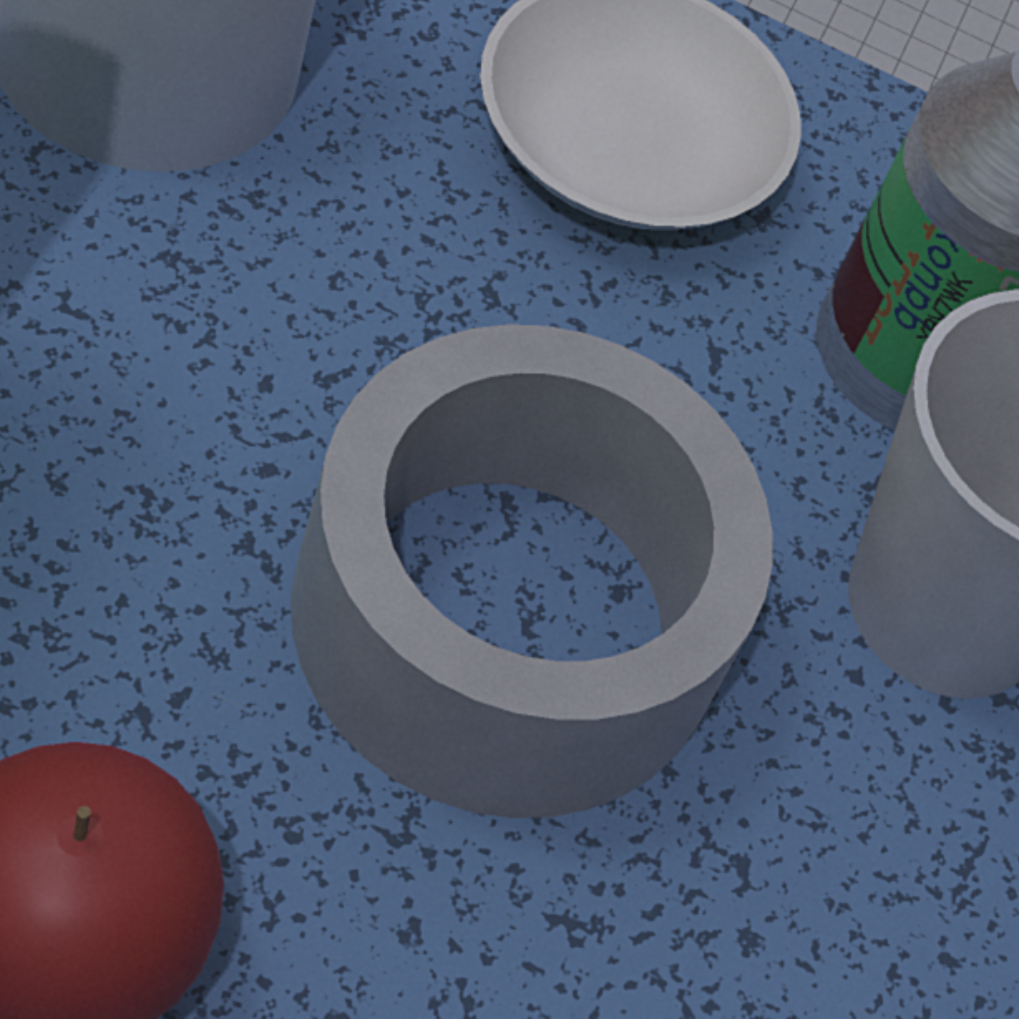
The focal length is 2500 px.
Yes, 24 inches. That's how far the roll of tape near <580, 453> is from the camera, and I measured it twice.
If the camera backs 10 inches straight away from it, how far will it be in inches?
34

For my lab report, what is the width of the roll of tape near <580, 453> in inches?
3.9

